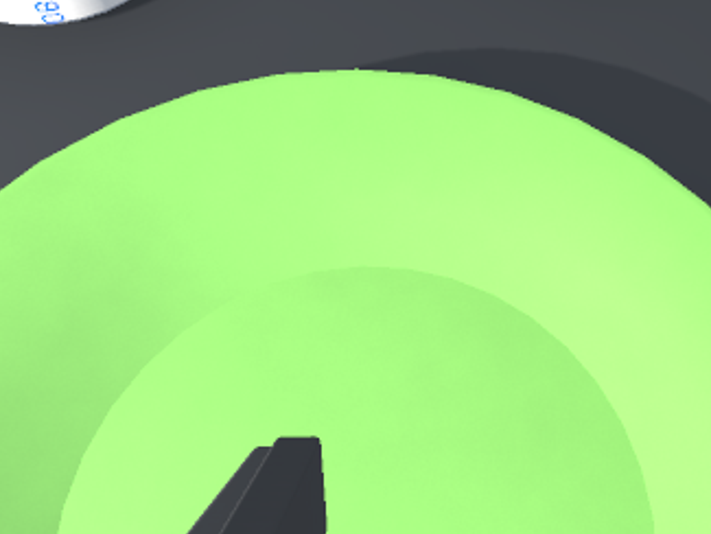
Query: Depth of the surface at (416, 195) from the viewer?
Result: 9.5 inches
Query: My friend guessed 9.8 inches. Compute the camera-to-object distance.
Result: 9.5 inches
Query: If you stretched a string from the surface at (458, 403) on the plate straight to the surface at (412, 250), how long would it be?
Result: 1.9 inches
